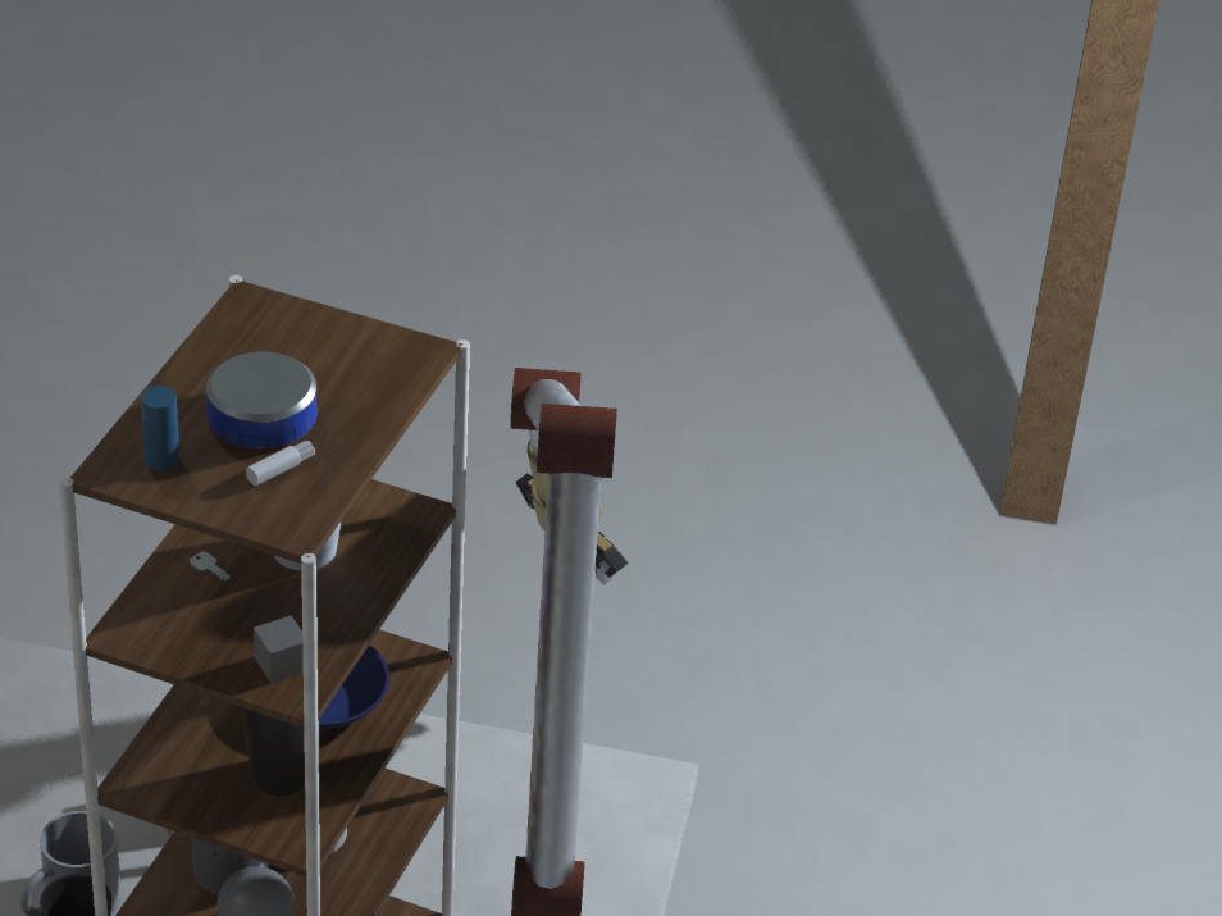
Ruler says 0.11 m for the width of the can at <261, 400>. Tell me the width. 0.11 m
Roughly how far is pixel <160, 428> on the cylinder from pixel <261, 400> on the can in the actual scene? 0.11 m
